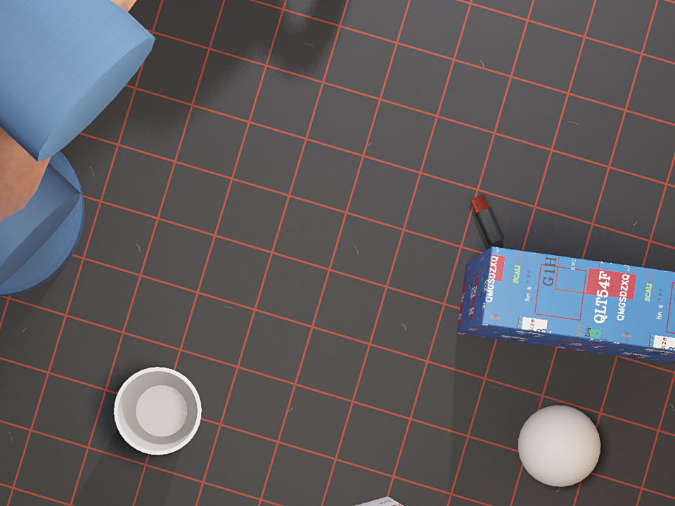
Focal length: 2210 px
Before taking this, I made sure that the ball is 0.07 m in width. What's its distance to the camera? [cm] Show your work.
Real span ≈ 7.0 cm (as stated)
Opposite edges: (518, 446), (600, 446)
Span in pixels = 600 − 518 = 82 px
Distance from the camera = focal length × real span / span in pixels = 2210 × 7.0 / 82 = 188.7 cm
